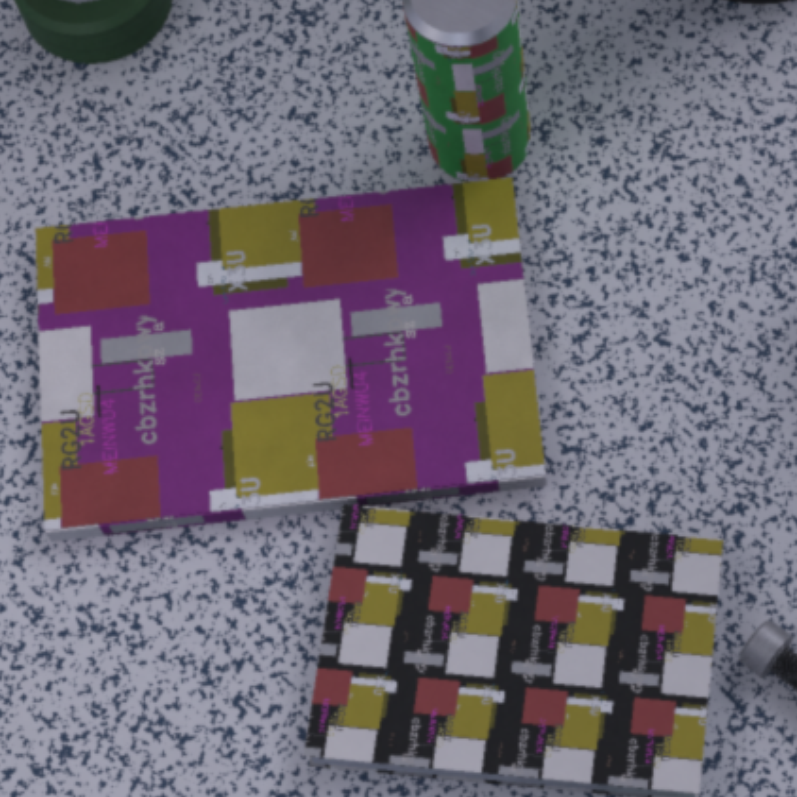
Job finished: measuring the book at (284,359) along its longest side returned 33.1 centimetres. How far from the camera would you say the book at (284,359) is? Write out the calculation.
Physical size ≈ 33.1 cm (given)
Edge pixels: (40, 385), (530, 330)
Size in pixels = √((530 - 40)² + (385 - 330)²) = 493 px
Focal length ≈ 2270 px
Depth = focal length × physical size / size in pixels = 2270 × 33.1 / 493 = 152.4 cm
